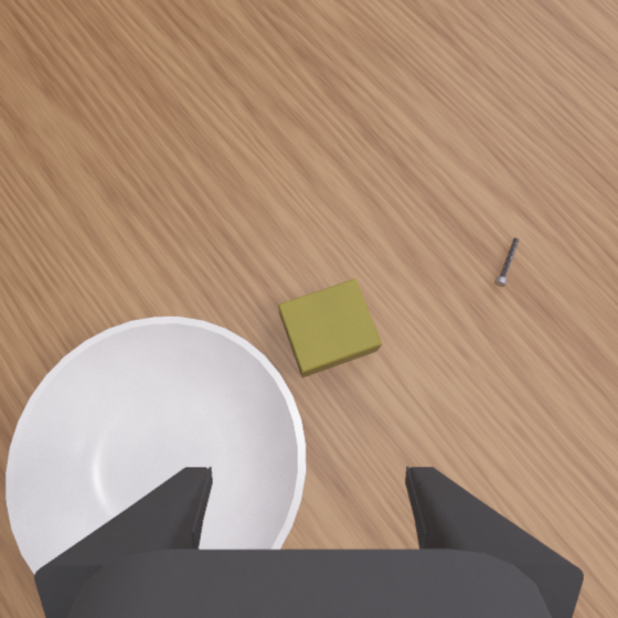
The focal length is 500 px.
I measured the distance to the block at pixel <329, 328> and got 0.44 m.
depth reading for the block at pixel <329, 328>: 0.44 m.
